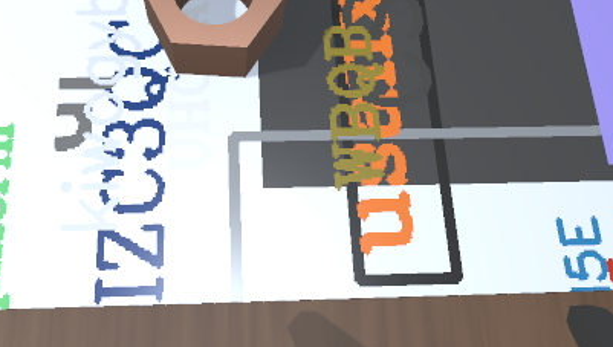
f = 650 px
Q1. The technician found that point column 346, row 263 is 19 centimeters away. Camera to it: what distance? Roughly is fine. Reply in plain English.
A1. Along the camera's viewing axis, point column 346, row 263 is 19 centimeters out.

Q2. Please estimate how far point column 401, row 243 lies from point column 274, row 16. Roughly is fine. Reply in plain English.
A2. The 3D distance between point column 401, row 243 and point column 274, row 16 comes to 8 centimeters.

